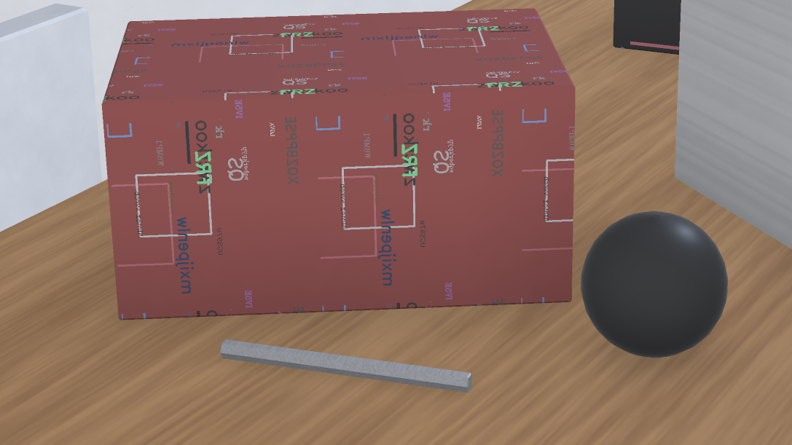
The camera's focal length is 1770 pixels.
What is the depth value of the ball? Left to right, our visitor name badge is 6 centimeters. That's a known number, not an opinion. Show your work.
Actual size ≈ 3.9 cm
Edges: (581, 284), (727, 284)
Size in pixels = 727 - 581 = 146 px
Distance = focal length · actual size / size in pixels = 1770 · 3.9 / 146 = 47.3 cm
